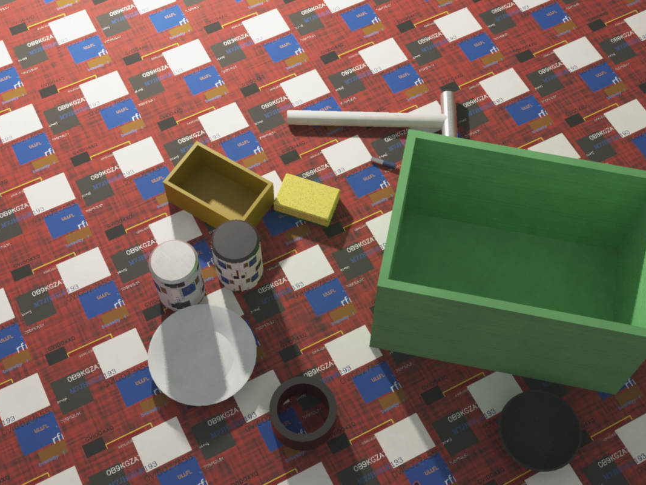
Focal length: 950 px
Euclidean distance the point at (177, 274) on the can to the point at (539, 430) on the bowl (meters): 0.6
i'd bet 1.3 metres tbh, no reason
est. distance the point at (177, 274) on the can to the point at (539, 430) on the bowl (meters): 0.6
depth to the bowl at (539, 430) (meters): 1.4
